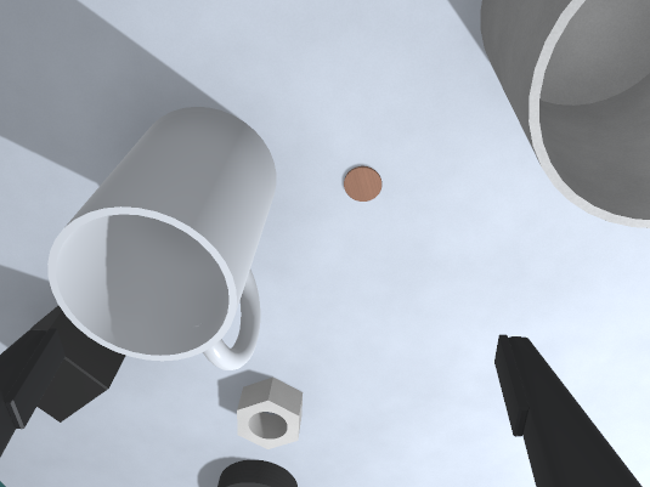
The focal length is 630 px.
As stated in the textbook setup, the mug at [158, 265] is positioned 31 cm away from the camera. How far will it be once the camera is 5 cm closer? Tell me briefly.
That comes to 26 cm.

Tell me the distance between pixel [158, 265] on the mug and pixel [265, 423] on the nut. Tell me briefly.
Straight line: 15.6 cm.

